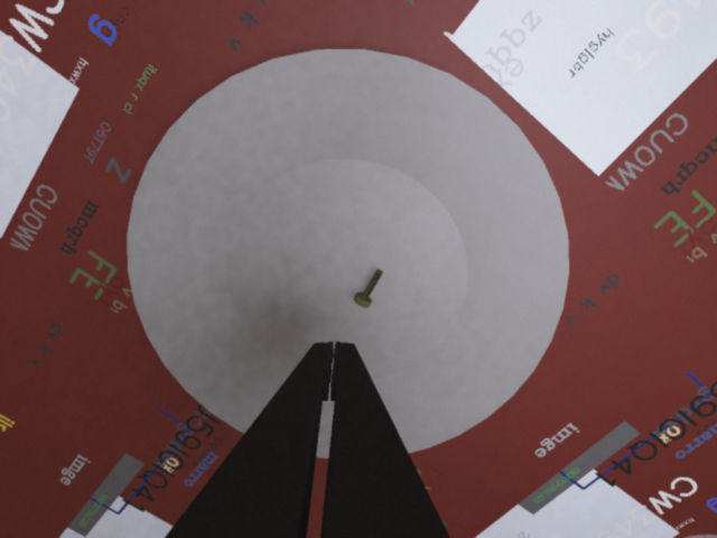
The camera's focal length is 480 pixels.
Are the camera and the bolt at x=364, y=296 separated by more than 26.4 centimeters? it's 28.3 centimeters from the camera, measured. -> Yes
